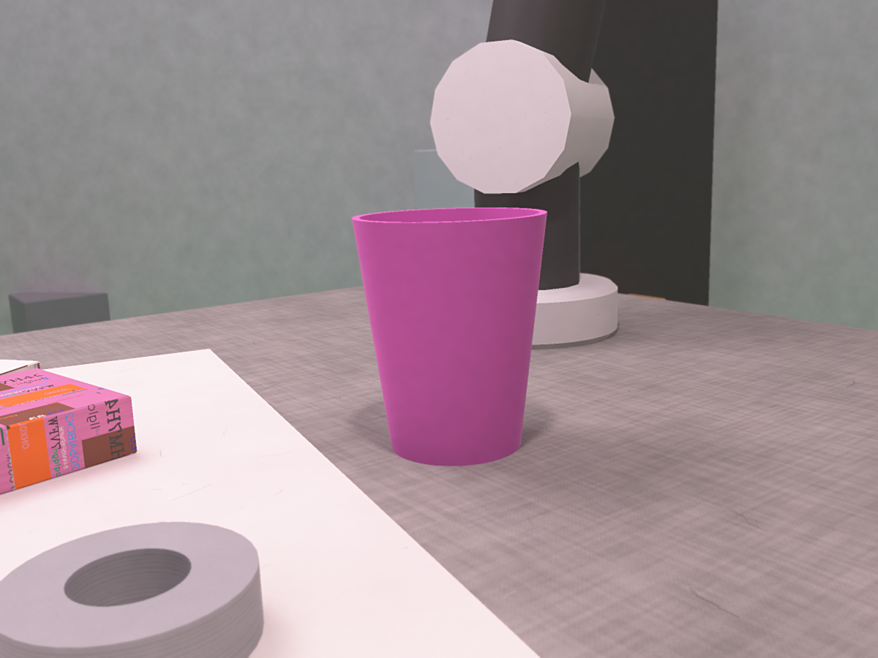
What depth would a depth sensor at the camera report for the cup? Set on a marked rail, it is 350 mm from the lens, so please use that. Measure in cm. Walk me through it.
Depth ≈ 35.0 cm (from the question)
No estimate is needed, so the answer is 35.0 cm.
